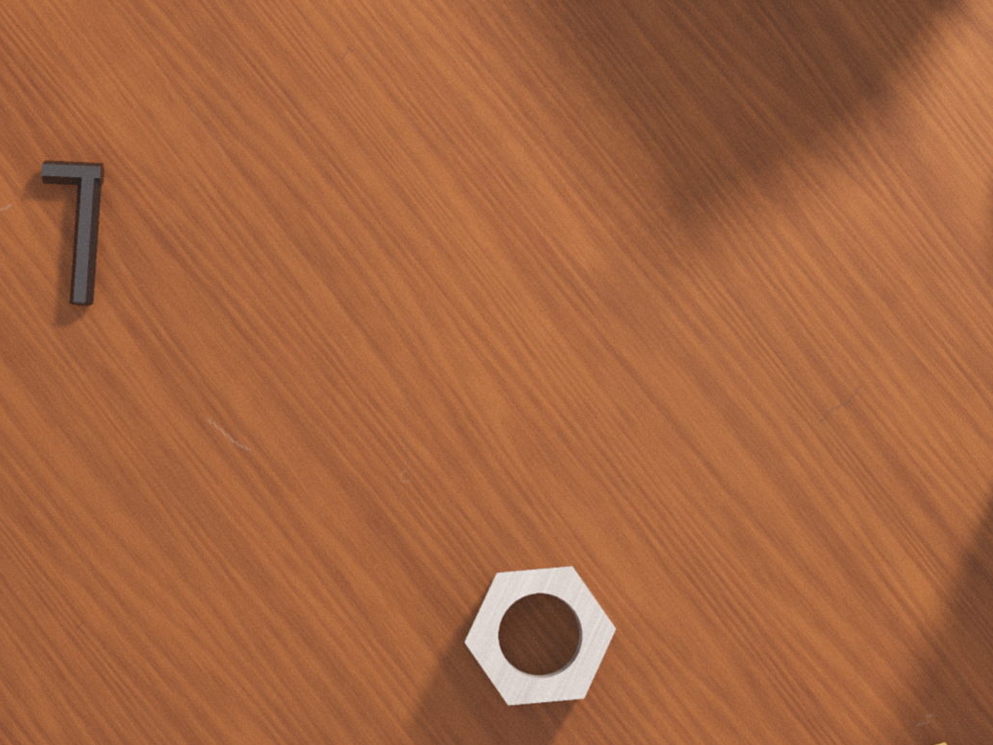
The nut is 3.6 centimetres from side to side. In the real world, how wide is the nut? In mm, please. 36 millimetres
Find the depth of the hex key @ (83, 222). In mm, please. 570 millimetres
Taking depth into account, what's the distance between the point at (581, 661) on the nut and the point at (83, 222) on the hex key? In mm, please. 189 millimetres
